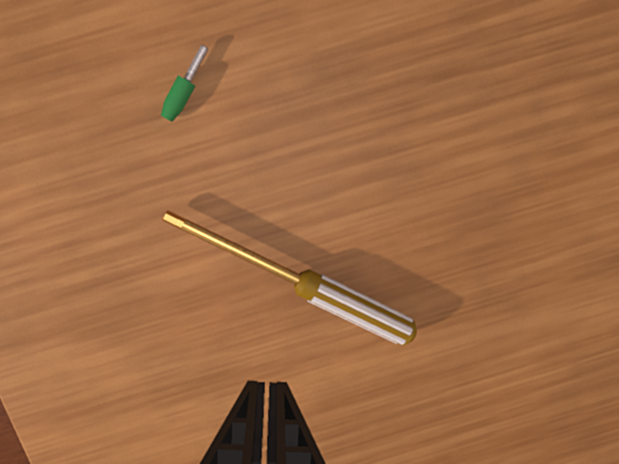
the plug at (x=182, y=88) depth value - 216 millimetres
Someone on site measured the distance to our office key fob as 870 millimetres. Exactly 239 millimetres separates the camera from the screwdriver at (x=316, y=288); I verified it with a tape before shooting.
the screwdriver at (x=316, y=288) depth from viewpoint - 239 millimetres
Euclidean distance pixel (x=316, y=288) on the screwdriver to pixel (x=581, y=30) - 187 millimetres
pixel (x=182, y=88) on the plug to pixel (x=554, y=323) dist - 241 millimetres
